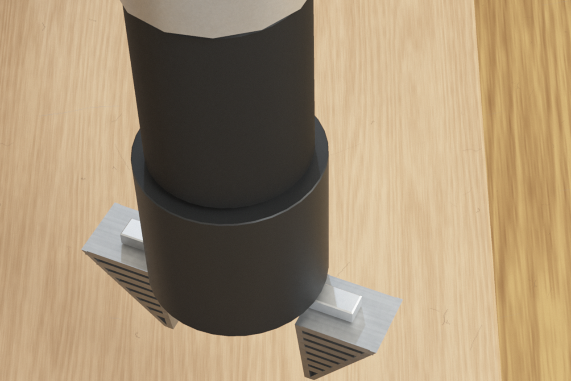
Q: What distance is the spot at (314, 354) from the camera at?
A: 52.5 cm.
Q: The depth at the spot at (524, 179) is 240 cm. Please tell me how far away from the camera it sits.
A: 240 cm.
